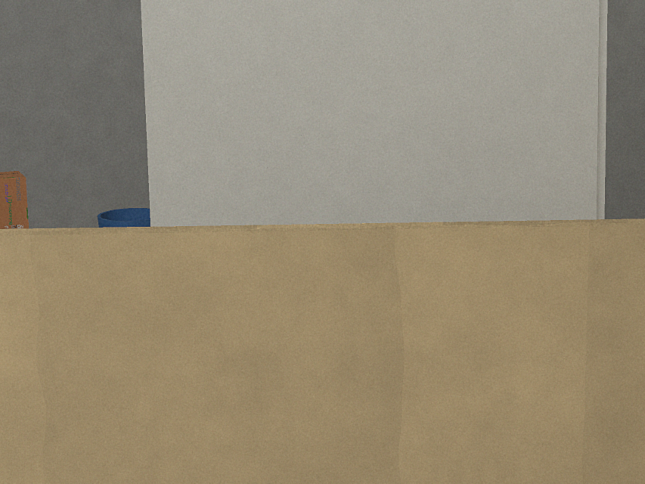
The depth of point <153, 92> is 156.8cm.
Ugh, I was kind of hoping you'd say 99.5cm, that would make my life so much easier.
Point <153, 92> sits 156.8cm from the camera.
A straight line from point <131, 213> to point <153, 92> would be 29.6cm long.
